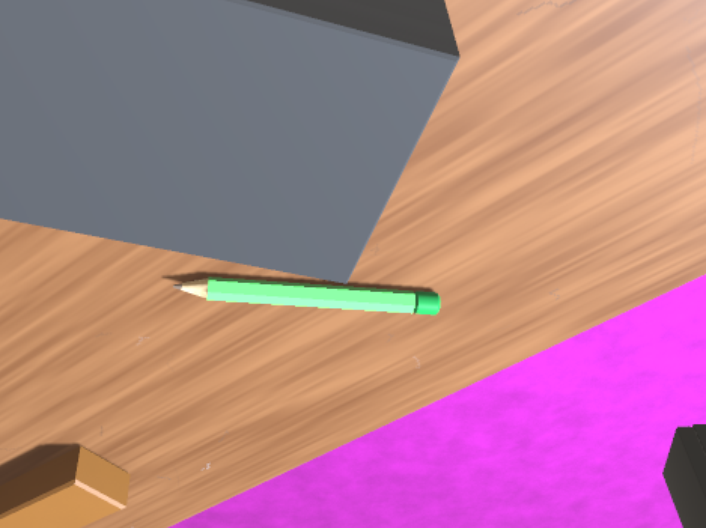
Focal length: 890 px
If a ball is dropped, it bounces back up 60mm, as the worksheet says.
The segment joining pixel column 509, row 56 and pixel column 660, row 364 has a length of 1490mm.
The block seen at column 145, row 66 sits 150mm from the camera.
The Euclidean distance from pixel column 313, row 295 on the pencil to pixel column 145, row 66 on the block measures 152mm.
